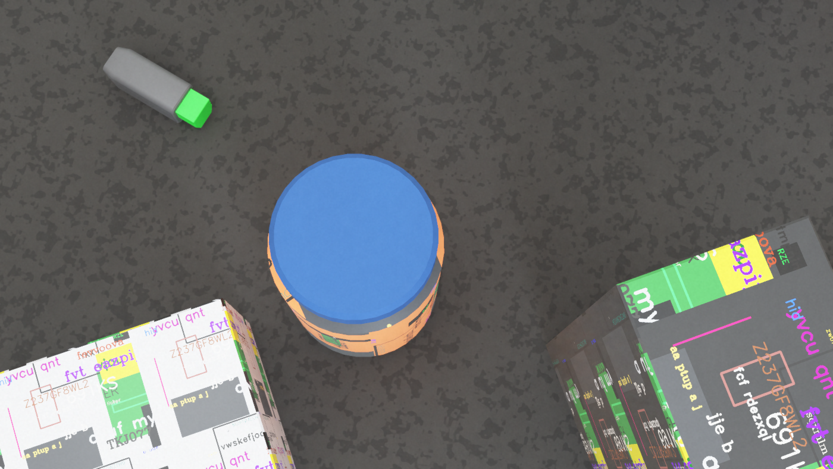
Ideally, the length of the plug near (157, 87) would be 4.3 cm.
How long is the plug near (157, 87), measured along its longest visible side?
It's about 5.1 cm long.
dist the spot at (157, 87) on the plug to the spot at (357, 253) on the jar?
roughly 16.3 cm
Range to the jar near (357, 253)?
38.9 cm from the camera.
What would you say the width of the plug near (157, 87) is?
The plug near (157, 87): about 1.8 cm.
